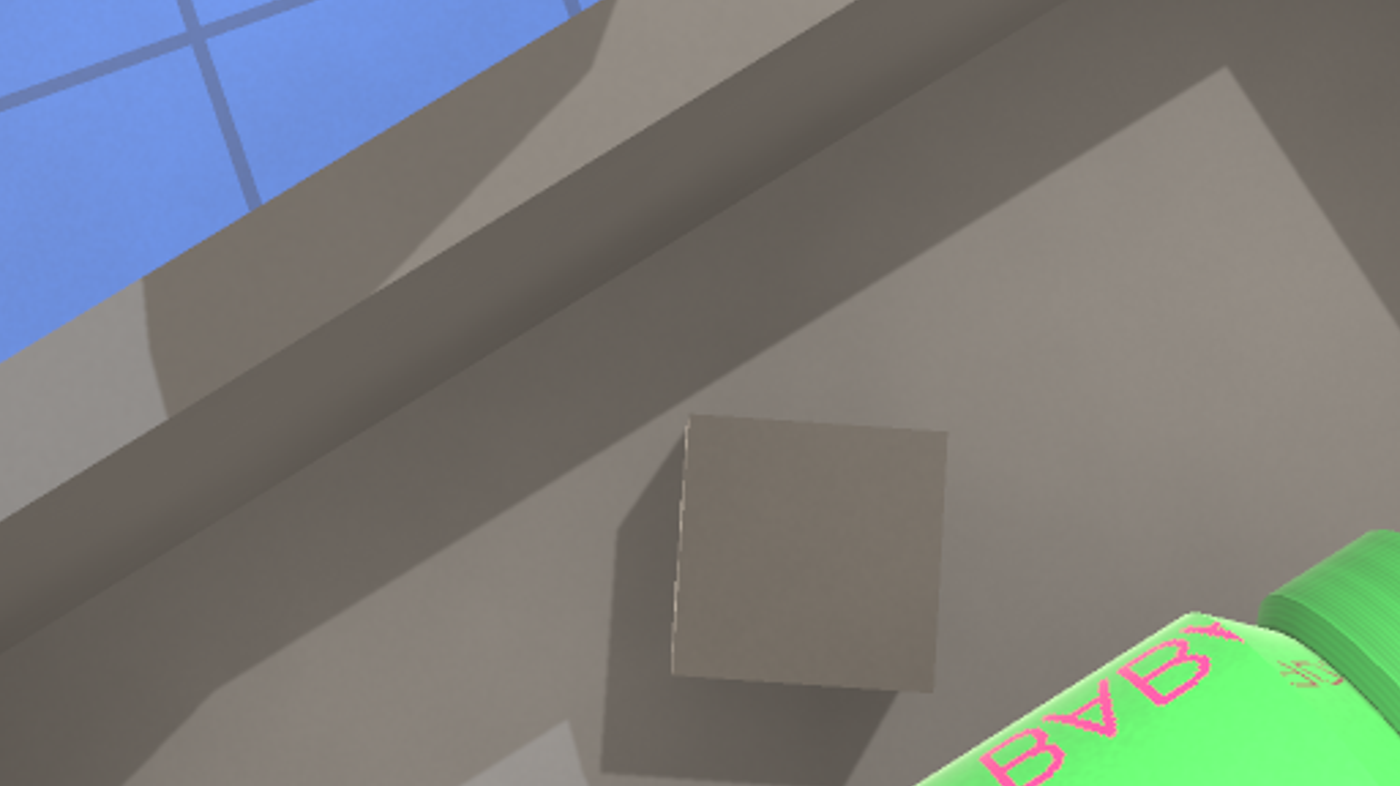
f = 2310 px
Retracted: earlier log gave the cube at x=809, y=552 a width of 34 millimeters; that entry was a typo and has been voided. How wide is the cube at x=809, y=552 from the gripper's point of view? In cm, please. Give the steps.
Distance ≈ 21.3 cm
Endpoints: (681, 545), (940, 562)
Apparent span = √((940 − 681)² + (562 − 545)²) = 260 px
Real span = distance × apparent span ÷ focal length = 21.3 × 260 ÷ 2310 = 2.4 cm
